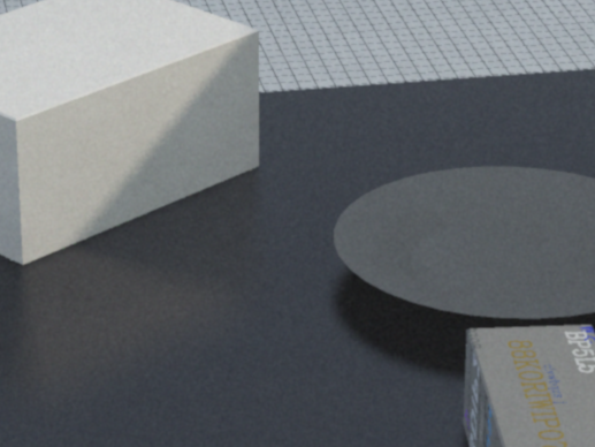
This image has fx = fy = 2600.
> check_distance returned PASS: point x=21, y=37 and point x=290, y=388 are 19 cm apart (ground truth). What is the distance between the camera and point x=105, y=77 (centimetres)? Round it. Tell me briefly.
87 cm from the camera.
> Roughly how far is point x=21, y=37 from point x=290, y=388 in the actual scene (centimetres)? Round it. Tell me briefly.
19 cm
